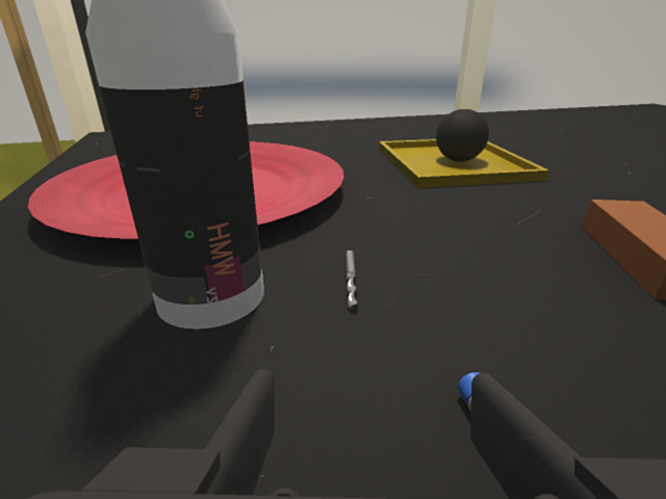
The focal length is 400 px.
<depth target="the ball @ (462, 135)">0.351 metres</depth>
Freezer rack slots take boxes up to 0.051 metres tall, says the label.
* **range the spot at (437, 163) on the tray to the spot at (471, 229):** 0.138 metres
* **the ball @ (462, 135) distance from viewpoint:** 0.351 metres
